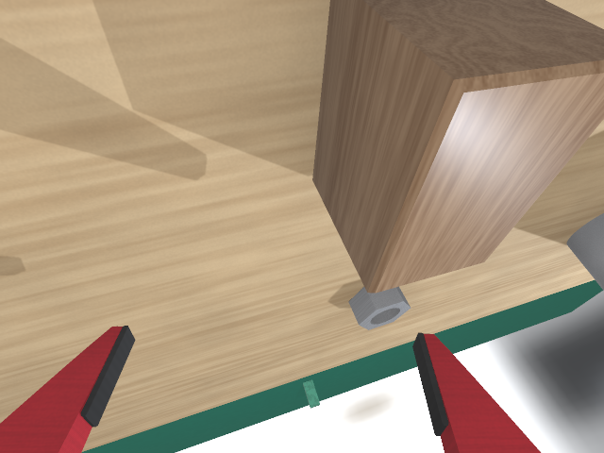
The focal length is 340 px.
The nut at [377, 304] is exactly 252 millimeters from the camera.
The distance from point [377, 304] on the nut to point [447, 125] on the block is 203 millimeters.
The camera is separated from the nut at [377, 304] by 252 millimeters.
